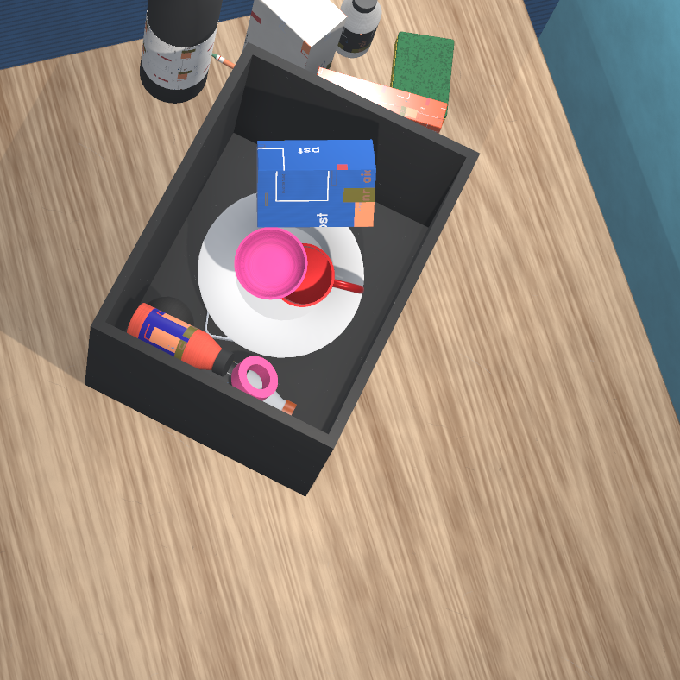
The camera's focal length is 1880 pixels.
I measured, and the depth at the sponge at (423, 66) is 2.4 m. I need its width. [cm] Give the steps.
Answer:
Depth = 240.0 cm (from the question)
Edges: (393, 63), (450, 70)
Span in pixels = sqrt((450 - 393)^2 + (70 - 63)^2) = 57 px
Real span = depth * span in pixels / focal length = 240.0 * 57 / 1880 = 7.3 cm
